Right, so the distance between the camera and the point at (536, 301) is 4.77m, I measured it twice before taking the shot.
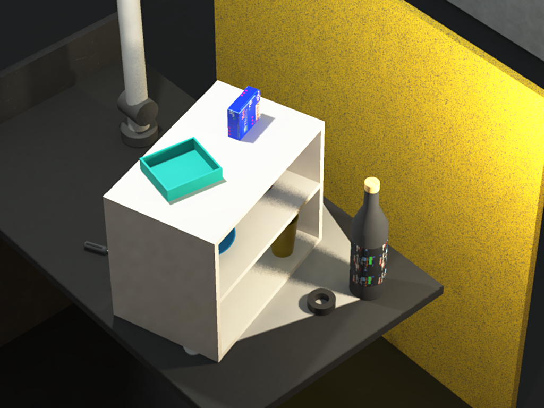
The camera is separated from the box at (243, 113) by 3.63m.
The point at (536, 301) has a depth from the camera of 4.77m.
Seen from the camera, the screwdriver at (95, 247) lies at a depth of 3.9m.
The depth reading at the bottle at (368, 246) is 3.69m.
